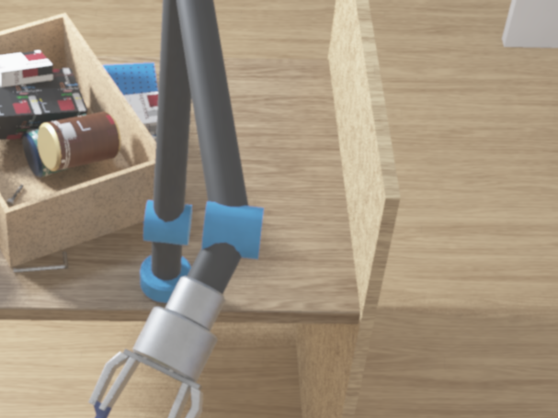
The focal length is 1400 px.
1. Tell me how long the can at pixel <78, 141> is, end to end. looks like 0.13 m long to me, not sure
0.12 m.
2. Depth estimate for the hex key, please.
Roughly 2.1 m from the viewpoint.
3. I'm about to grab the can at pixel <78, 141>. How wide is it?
0.07 m, roughly.
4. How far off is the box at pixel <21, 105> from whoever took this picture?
The depth is 2.21 m.
